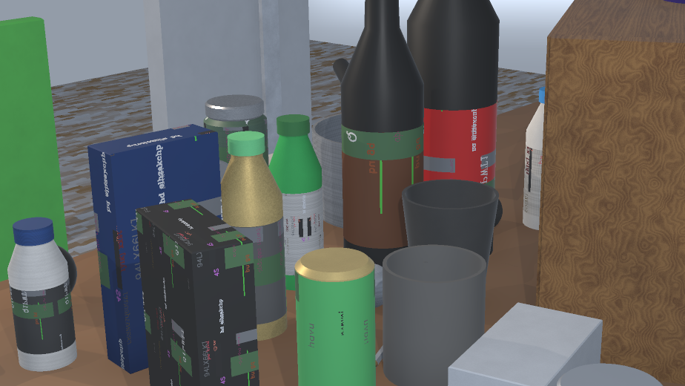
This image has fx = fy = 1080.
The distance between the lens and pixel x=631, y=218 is 79 cm.
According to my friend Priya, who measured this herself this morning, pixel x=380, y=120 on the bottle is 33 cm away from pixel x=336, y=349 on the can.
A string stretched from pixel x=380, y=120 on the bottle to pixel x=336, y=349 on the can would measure 33 cm.
